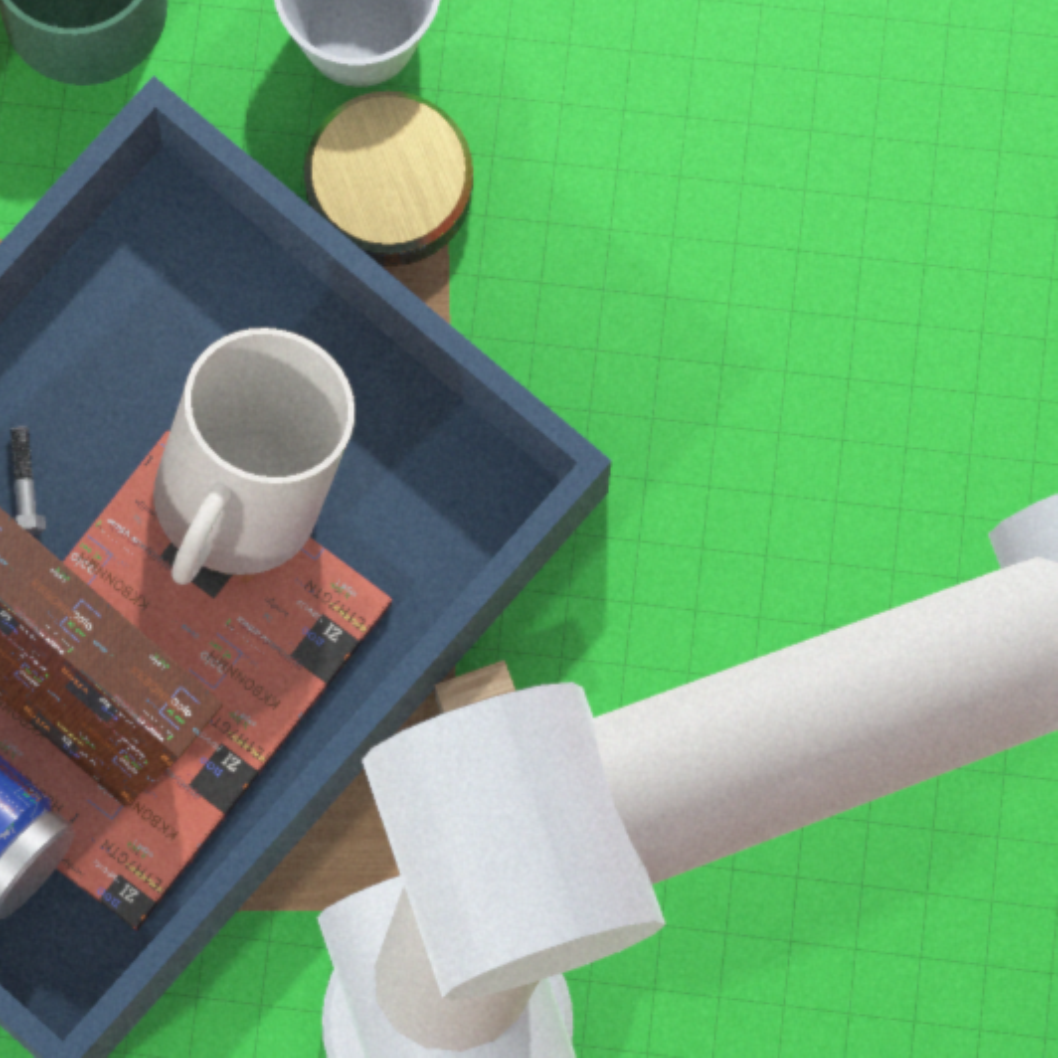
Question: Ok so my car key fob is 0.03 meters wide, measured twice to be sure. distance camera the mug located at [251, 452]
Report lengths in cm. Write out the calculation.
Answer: Physical size: about 8.0 cm
Edges: (170, 436), (327, 488)
Size in the image = sqrt((327 - 170)^2 + (488 - 436)^2) = 165 px
Focal length: about 5640 px
Distance from the camera = focal length * physical size / size in the image = 5640 * 8.0 / 165 = 273.5 cm
